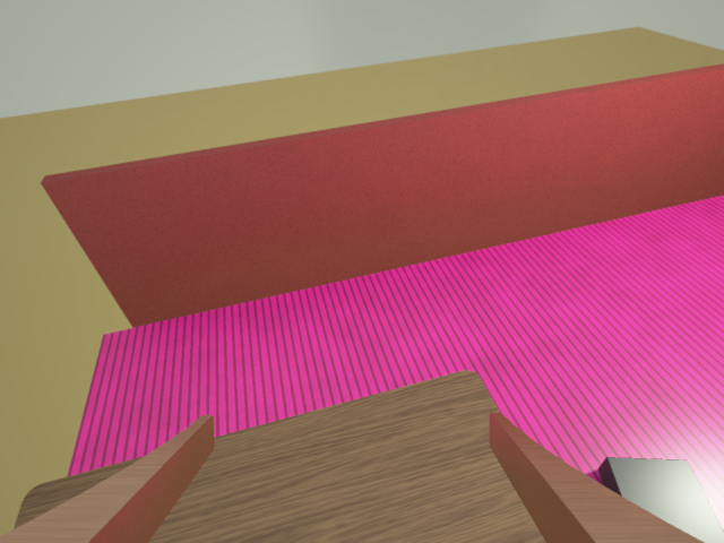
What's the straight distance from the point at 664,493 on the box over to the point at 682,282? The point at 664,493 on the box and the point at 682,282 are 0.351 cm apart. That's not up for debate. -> 0.351 cm can't be right. It looks like about 0.351 m.
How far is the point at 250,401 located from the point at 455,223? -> 0.473 m
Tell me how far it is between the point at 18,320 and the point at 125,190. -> 1.814 m
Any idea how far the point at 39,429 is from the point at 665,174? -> 1.993 m
